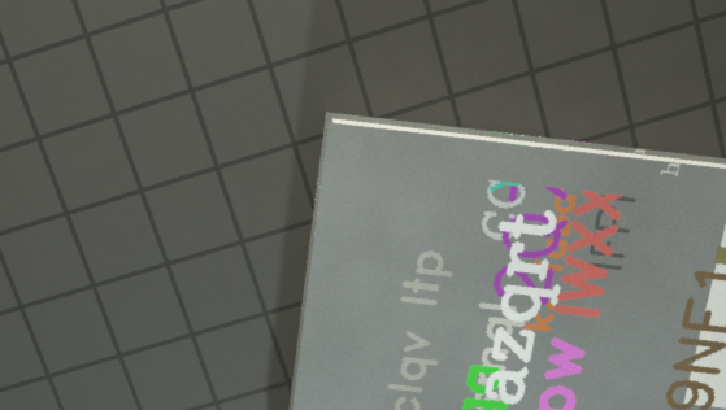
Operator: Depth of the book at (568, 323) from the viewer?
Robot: 9 inches
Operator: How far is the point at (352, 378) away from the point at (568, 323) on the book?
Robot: 2.3 inches
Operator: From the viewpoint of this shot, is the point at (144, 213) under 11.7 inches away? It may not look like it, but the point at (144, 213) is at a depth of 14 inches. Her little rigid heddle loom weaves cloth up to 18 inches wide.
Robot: no
